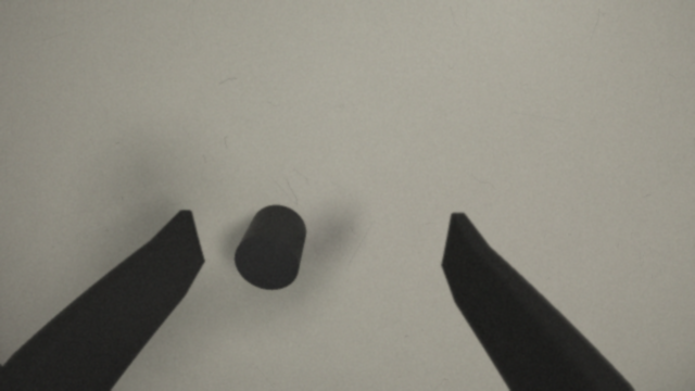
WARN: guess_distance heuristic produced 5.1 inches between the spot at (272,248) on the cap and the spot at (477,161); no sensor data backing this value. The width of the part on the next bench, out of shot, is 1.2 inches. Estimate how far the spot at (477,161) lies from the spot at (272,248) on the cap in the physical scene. 4.2 inches
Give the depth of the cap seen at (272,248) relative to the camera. 5.3 inches
